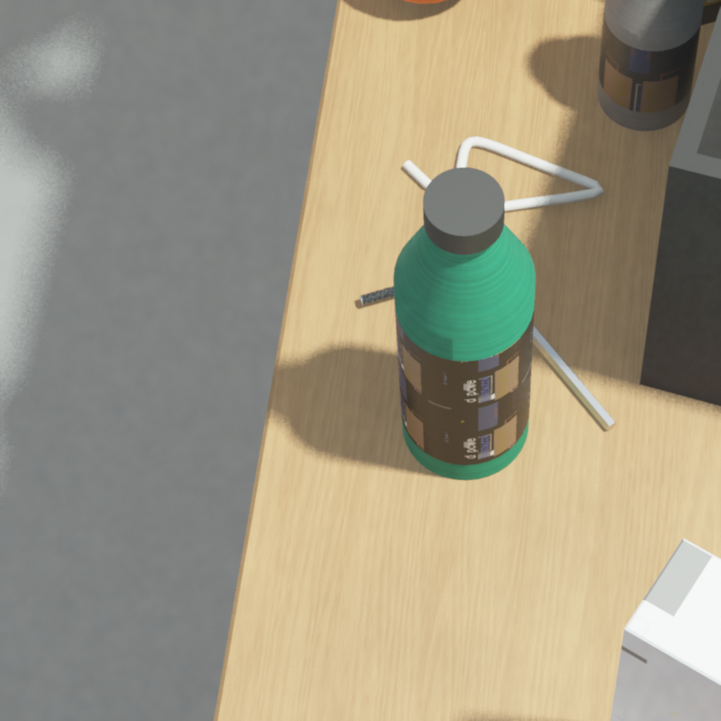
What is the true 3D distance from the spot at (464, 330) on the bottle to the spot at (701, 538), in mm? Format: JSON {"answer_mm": 163}
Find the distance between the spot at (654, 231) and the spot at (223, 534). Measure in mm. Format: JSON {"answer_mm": 843}
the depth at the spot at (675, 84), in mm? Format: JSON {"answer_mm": 1027}
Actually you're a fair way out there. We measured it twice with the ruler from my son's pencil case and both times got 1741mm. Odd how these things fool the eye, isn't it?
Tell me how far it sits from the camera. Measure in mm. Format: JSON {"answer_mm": 1741}
